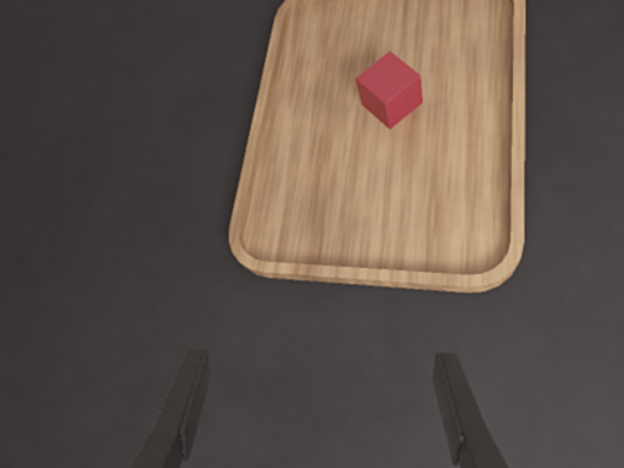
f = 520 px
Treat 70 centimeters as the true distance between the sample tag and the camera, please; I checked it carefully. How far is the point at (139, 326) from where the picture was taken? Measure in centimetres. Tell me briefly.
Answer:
39.4 centimeters.
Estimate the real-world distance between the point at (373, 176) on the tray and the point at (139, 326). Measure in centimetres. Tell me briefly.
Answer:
20.9 centimeters or so.
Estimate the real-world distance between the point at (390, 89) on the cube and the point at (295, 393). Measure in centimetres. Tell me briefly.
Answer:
approx 22.2 centimeters
